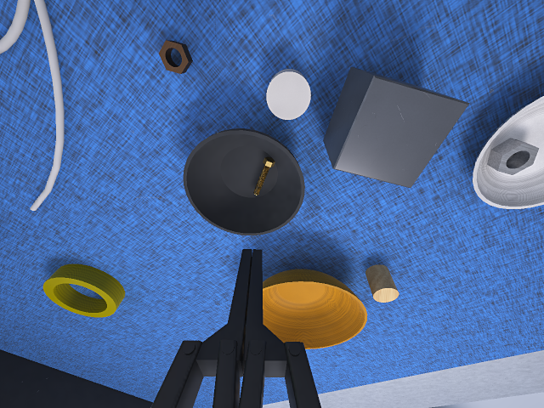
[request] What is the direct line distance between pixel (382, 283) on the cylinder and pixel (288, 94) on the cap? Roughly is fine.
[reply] 24 cm.
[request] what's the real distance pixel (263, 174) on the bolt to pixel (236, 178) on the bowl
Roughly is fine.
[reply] 3 cm.
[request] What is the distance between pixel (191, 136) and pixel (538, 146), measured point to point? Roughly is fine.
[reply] 31 cm.
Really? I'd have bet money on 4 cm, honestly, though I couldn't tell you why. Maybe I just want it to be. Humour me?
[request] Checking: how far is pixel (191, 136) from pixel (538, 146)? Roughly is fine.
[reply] 31 cm.
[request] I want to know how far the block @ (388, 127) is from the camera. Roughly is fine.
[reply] 14 cm.
